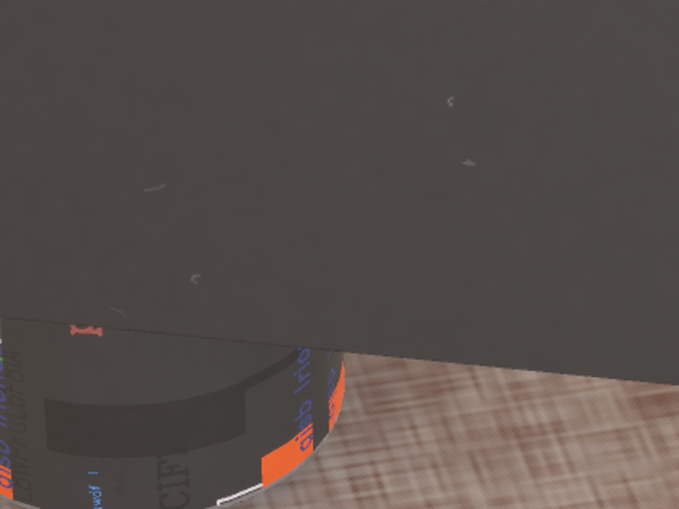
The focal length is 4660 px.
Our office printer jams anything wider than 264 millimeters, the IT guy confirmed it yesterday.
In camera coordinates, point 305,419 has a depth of 798 millimeters.
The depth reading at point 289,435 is 795 millimeters.
